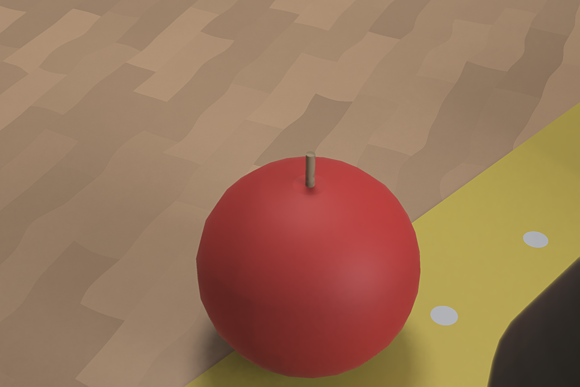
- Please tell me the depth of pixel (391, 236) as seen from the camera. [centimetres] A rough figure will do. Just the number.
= 25
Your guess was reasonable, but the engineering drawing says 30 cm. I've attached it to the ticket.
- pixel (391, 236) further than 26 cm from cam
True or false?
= true
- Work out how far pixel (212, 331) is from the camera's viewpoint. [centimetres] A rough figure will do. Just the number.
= 35
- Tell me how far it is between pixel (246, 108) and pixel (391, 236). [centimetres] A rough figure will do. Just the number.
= 18
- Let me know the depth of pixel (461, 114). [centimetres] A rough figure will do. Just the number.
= 46
